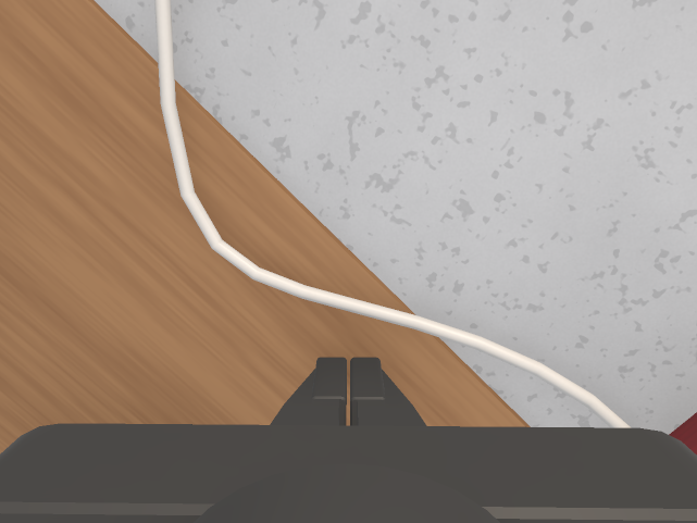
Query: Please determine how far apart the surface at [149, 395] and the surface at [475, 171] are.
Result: It's about 12.5 cm.
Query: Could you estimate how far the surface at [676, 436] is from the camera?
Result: About 16.2 cm from the camera.
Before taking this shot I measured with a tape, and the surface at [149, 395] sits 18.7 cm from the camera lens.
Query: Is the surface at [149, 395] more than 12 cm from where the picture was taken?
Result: Yes
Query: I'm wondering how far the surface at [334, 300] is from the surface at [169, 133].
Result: I get 6.3 cm.
